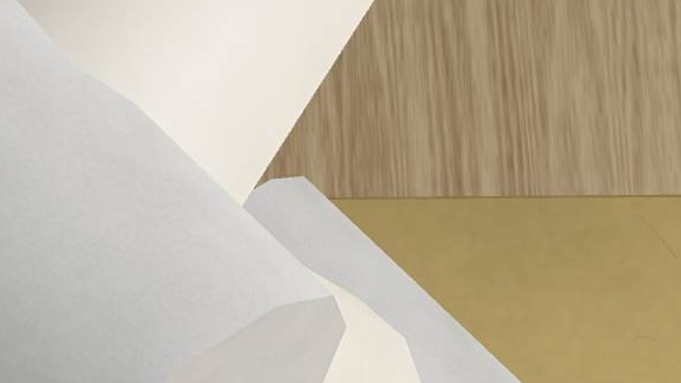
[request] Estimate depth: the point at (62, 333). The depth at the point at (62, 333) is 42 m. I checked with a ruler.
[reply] It looks closer to 41.9 cm, so I'd double-check that 42 m.
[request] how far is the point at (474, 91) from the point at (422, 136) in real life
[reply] 4.8 cm
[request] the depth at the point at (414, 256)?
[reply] 91.4 cm
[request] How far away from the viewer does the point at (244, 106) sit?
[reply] 49 cm
